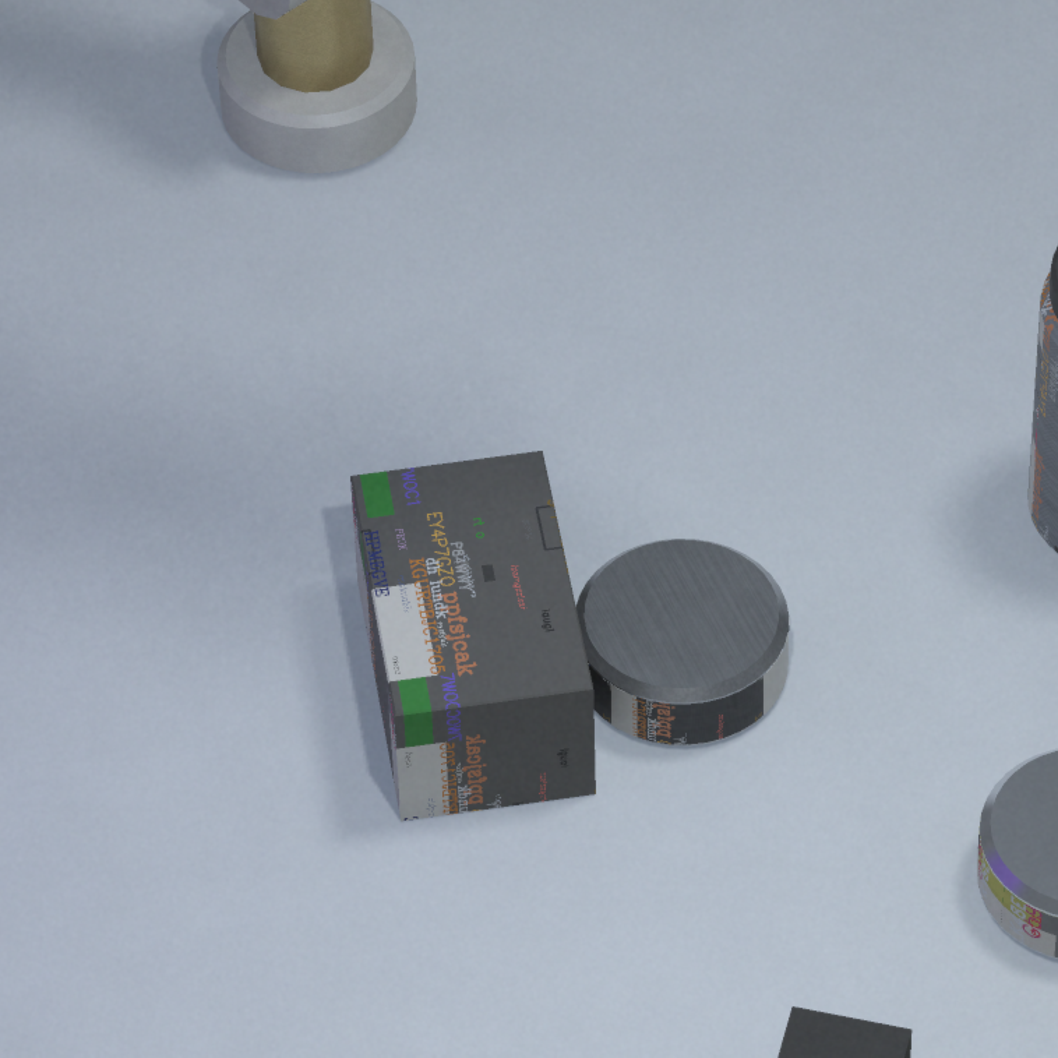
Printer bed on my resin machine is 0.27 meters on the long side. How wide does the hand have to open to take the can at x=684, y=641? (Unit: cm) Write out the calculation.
Depth: about 225.6 cm
Edges: (588, 659), (787, 622)
Size in pixels = sqrt((787 - 588)^2 + (659 - 622)^2) = 202 px
Focal length: about 5740 px
True size = depth * size in pixels / focal length = 225.6 * 202 / 5740 = 7.9 cm
